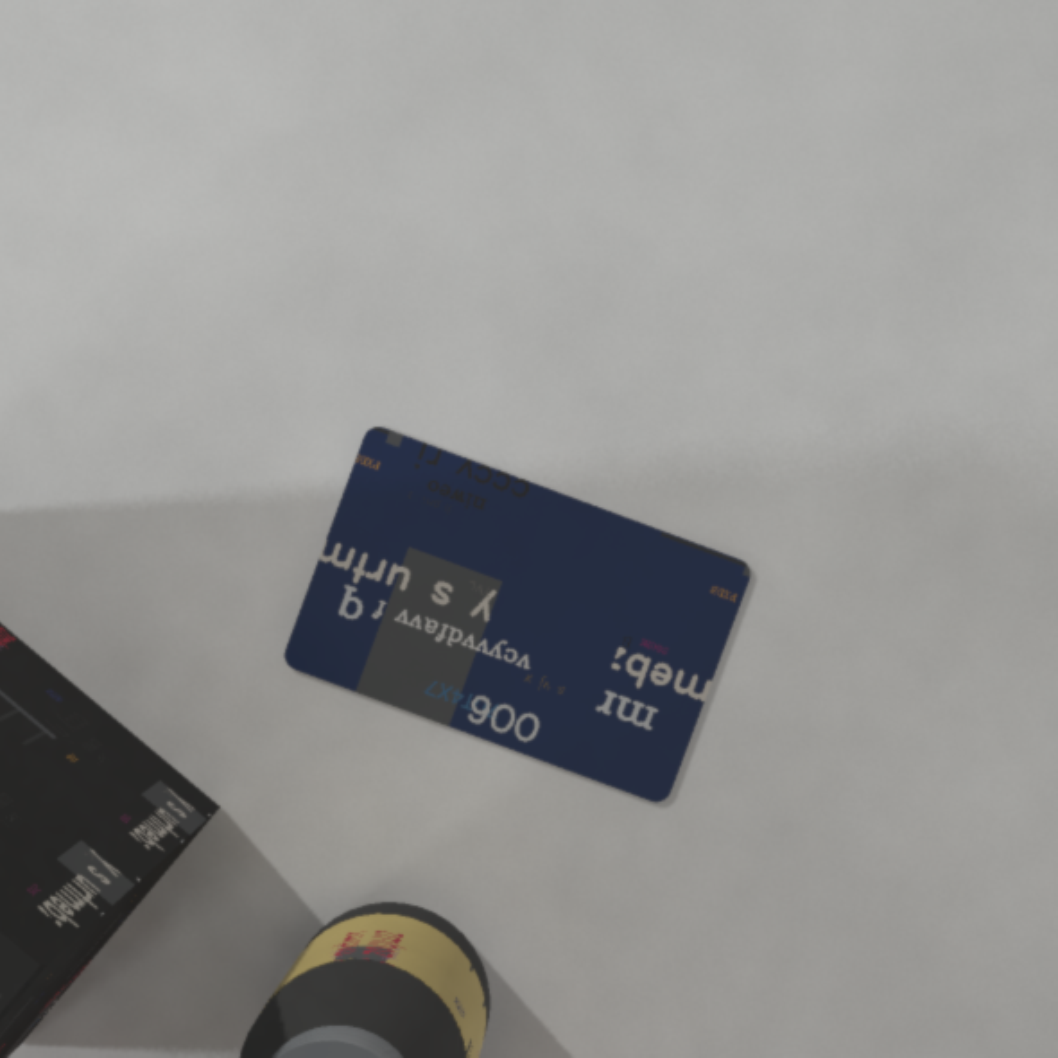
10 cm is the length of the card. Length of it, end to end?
10 cm.

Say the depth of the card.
77.1 cm.

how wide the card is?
6.3 cm.

